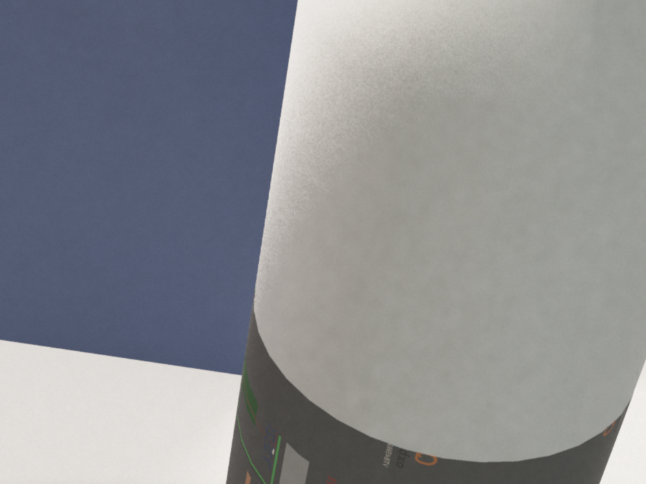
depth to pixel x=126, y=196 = 48 cm
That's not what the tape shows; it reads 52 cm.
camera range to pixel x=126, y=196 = 52 cm
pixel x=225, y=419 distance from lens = 54.8 cm
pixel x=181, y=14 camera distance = 47.4 cm
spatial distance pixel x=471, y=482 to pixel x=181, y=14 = 22.1 cm
